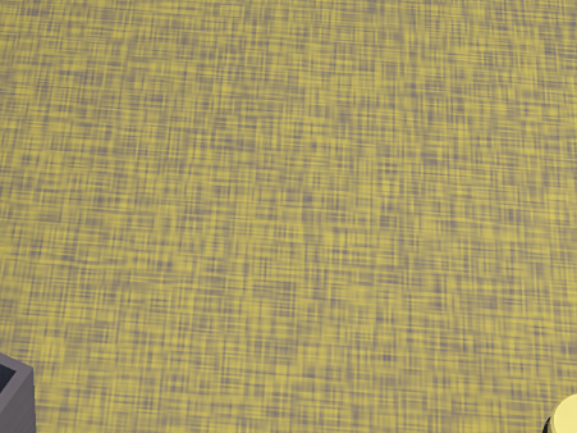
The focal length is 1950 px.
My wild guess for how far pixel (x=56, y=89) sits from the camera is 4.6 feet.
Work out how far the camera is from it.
About 5.6 feet.
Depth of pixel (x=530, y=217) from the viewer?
Pixel (x=530, y=217) sits about 5.4 feet away.
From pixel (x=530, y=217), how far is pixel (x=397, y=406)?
~0.8 feet
